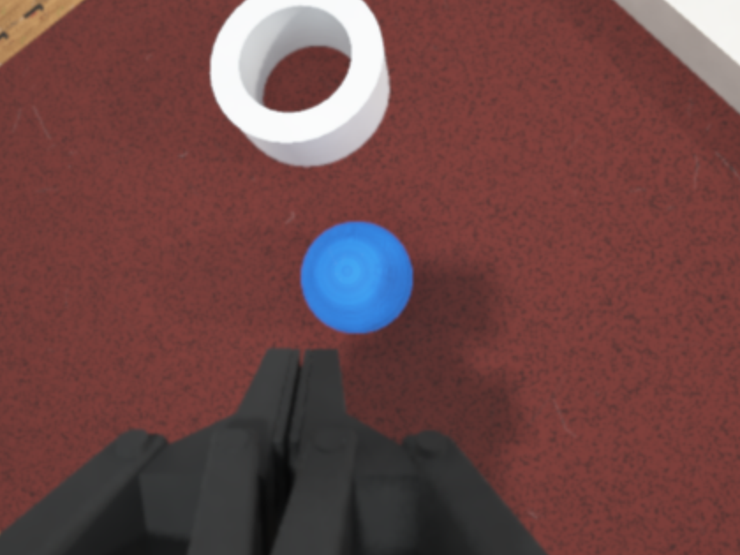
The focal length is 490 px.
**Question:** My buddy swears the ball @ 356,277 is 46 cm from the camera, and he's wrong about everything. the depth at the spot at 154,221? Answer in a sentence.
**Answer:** In camera coordinates, the spot at 154,221 has a depth of 35.3 cm.

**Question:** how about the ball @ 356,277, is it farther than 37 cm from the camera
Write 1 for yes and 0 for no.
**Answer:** 0

